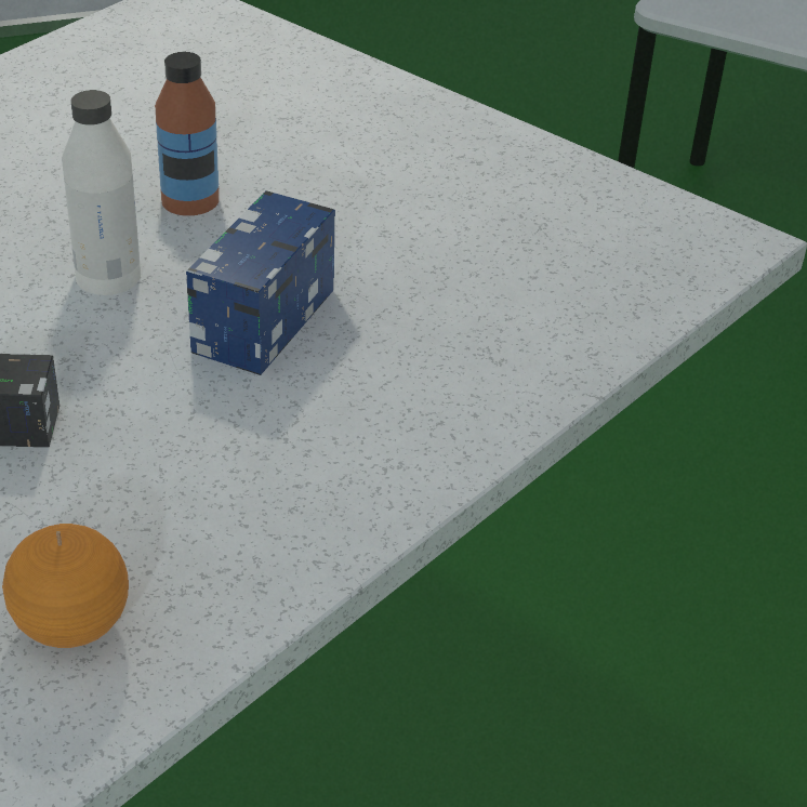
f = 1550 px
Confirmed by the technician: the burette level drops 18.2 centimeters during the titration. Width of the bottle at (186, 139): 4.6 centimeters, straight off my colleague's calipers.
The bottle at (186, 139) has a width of 4.6 centimeters.
